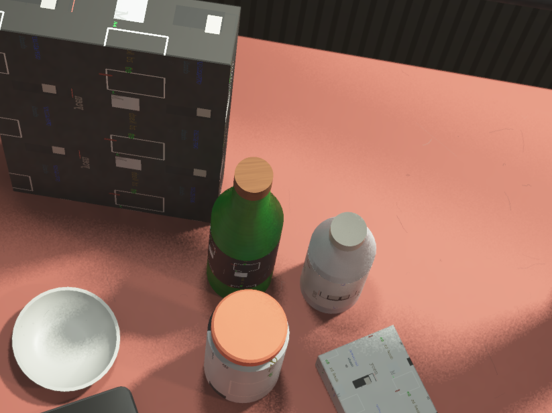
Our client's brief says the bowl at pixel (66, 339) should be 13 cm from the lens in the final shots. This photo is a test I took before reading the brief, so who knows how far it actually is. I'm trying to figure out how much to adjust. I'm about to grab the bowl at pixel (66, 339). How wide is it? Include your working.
Distance: about 134.1 cm
Endpoints: (12, 339), (119, 339)
Apparent size = 119 - 12 = 107 px
Focal length: about 1520 px
Real size = distance * apparent size / focal length = 134.1 * 107 / 1520 = 9.4 cm
